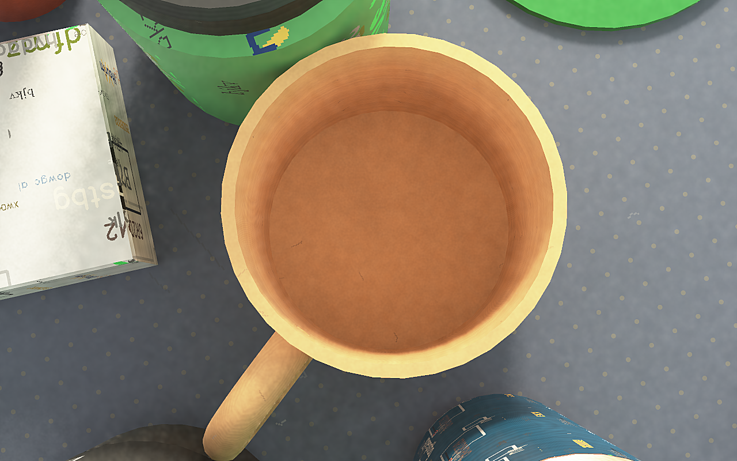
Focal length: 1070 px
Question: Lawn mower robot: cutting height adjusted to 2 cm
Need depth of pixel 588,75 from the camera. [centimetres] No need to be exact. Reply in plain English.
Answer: The distance from the camera to pixel 588,75 is 32 cm.

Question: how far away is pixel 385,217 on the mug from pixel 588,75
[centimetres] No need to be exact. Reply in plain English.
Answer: The vector from pixel 385,217 on the mug to pixel 588,75 has a length of 7 cm.

